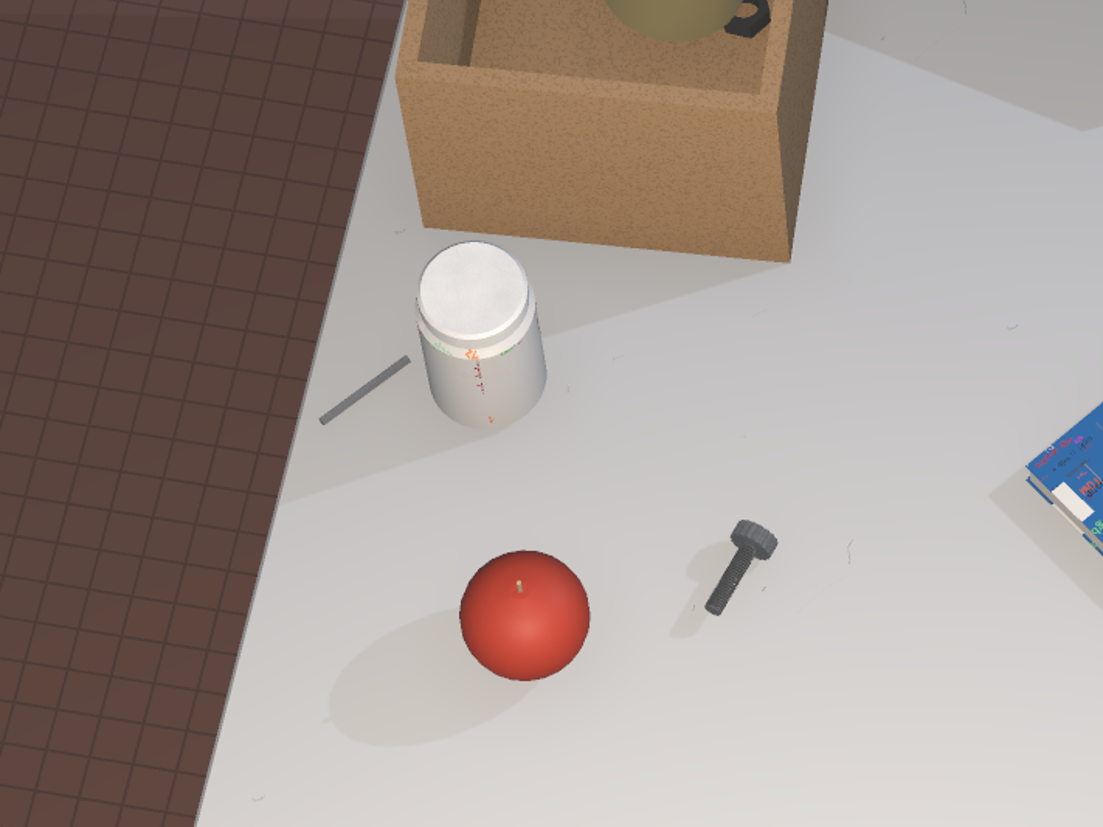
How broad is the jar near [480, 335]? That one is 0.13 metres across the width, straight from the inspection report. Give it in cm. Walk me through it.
Actual span ≈ 13.0 cm (given)
So the width is 13.0 cm.
